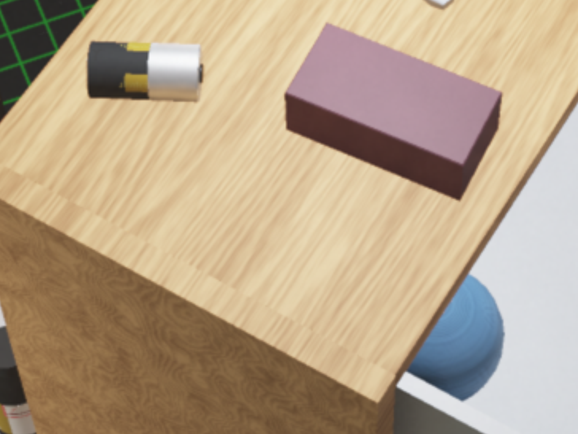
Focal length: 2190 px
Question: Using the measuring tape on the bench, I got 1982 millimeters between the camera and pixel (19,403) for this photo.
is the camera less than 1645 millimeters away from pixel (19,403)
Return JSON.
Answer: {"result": false}

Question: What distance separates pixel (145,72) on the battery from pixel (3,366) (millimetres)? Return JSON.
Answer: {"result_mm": 631}

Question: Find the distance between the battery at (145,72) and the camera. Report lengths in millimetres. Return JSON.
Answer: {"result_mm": 1372}

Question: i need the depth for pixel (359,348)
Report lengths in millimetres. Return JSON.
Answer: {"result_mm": 1310}

